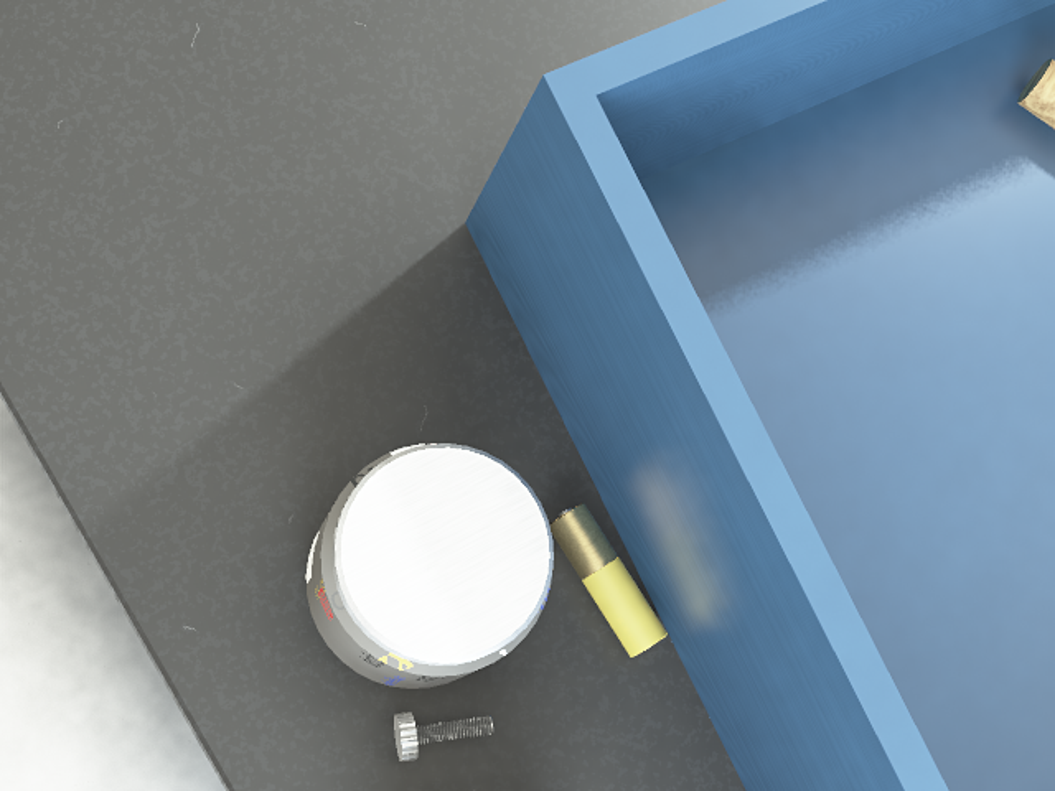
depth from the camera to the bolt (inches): 29.7
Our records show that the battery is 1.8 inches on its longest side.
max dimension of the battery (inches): 1.8
